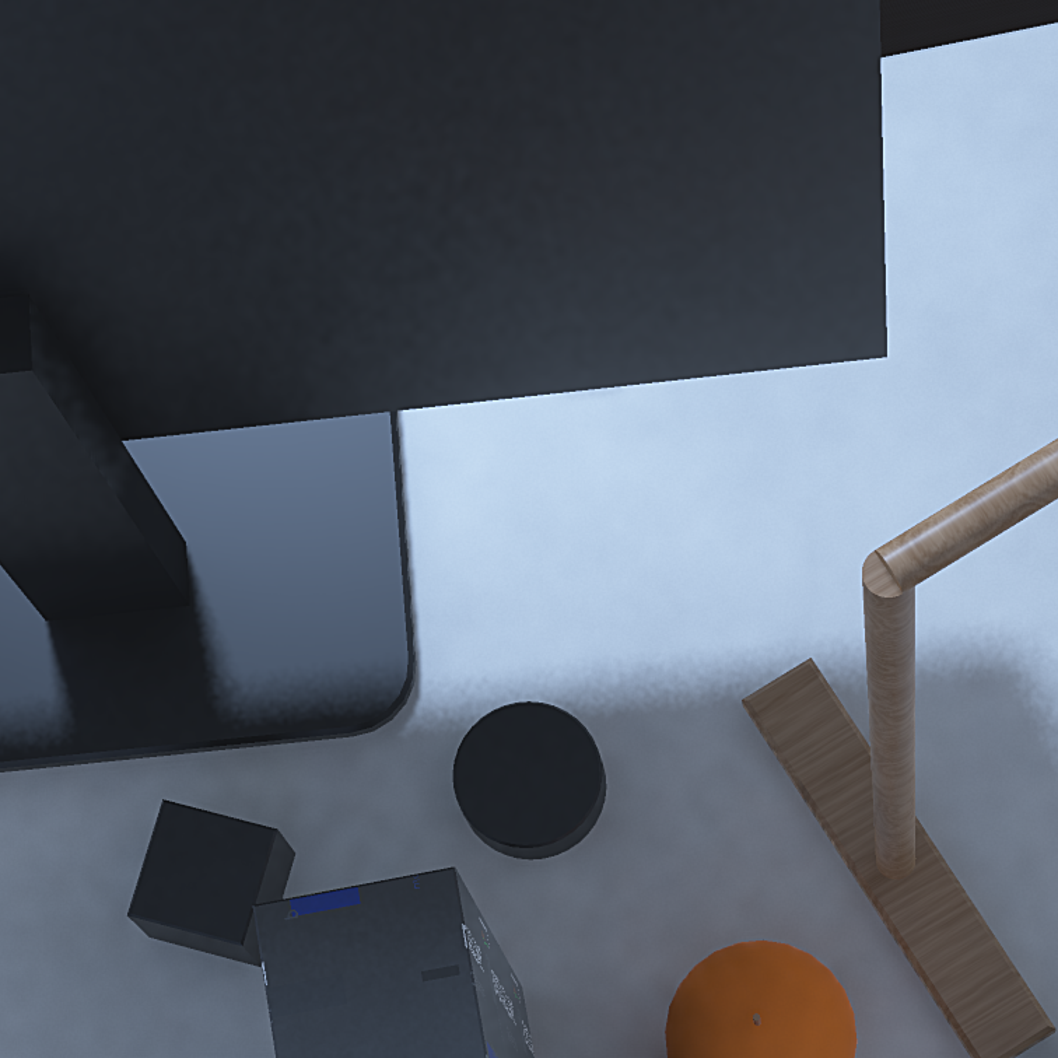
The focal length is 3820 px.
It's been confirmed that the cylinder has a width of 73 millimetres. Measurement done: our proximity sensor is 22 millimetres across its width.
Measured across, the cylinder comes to 73 millimetres.
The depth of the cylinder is 1882 millimetres.
